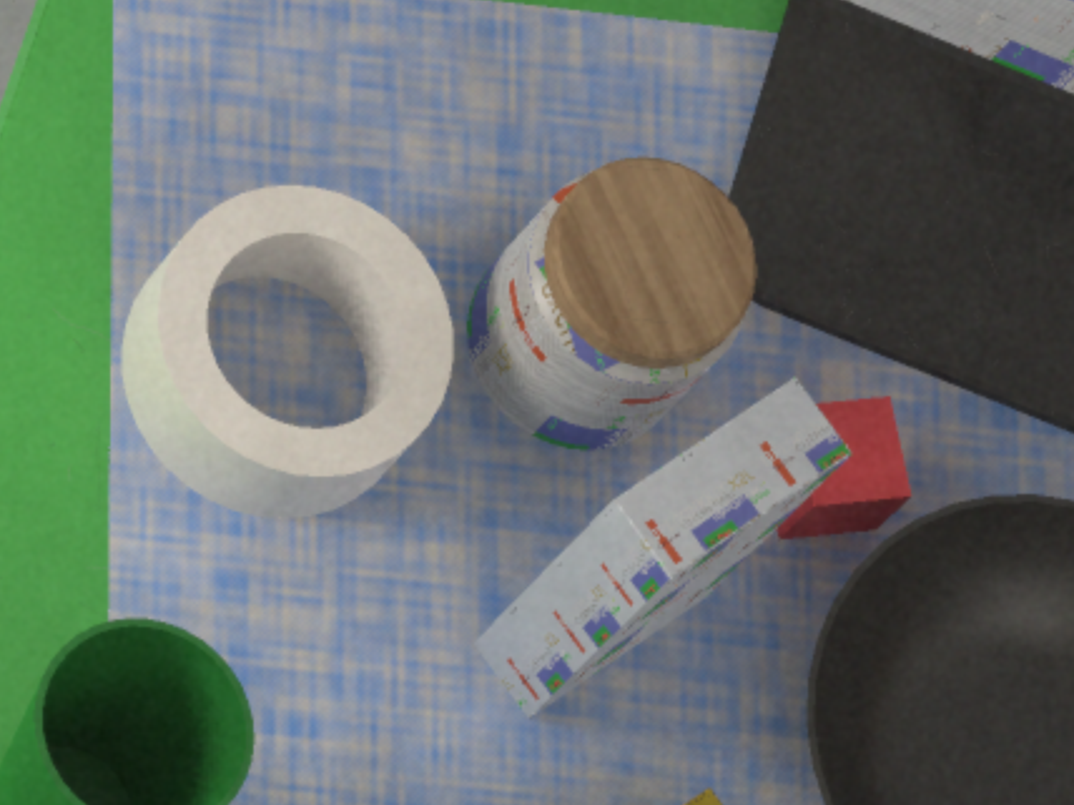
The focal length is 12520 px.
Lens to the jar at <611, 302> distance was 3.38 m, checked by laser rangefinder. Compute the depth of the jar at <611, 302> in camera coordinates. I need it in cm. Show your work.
Depth: about 338.0 cm (as stated)
So the depth is 338.0 cm.
